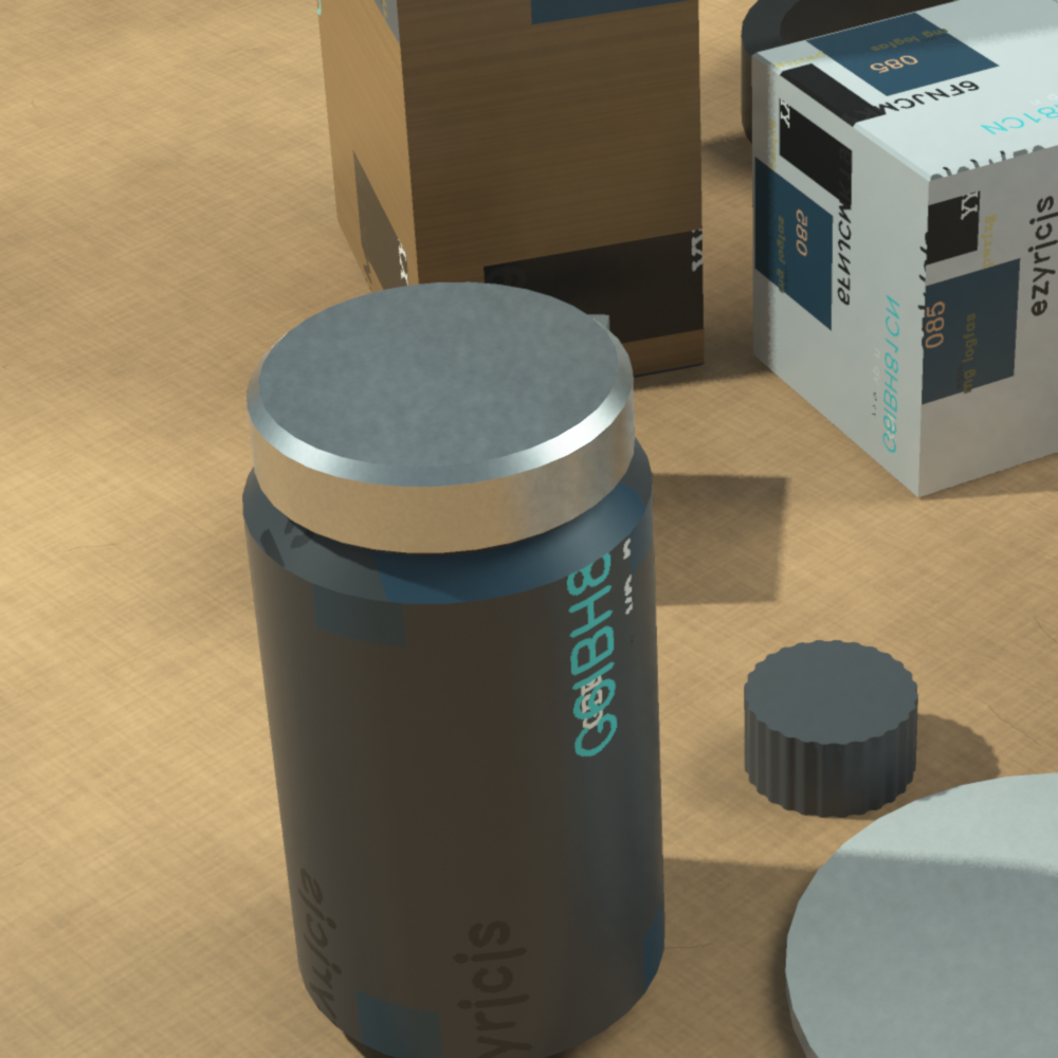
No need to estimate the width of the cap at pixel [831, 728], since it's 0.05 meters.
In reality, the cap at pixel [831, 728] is 0.05 meters wide.
